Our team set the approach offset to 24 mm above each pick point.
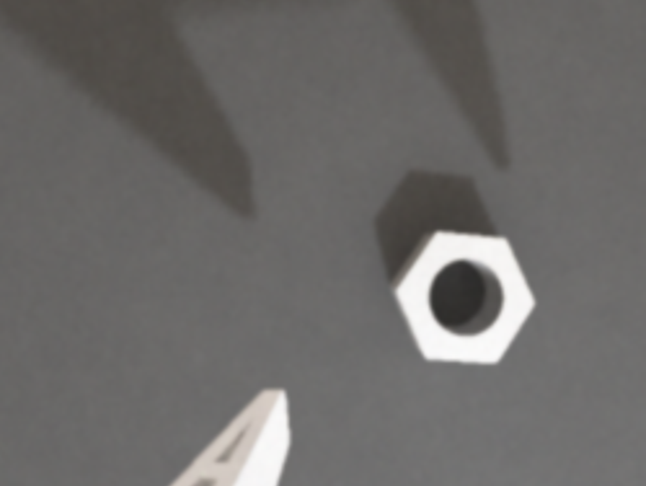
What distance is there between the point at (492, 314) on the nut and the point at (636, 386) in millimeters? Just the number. 56
